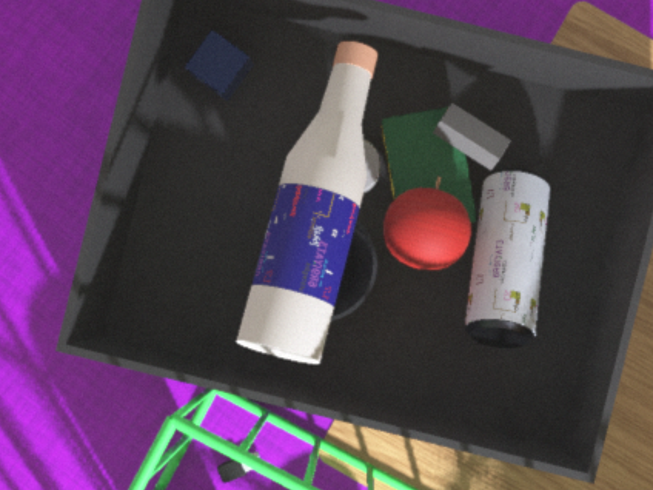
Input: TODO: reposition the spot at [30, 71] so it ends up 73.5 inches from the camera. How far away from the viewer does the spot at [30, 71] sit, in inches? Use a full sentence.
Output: The spot at [30, 71] has a depth from the camera of 36.9 inches.
